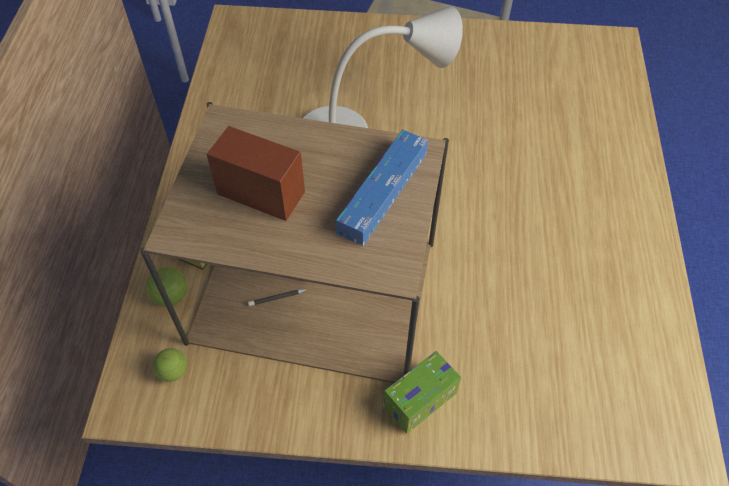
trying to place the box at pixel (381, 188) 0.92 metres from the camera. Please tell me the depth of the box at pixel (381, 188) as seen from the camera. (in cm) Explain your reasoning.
Physical size ≈ 5.4 cm
Edges: (368, 177), (396, 196)
Size in the image = √((396 - 368)² + (196 - 177)²) = 34 px
Focal length ≈ 720 px
Distance = focal length · physical size / size in the image = 720 · 5.4 / 34 = 114.4 cm
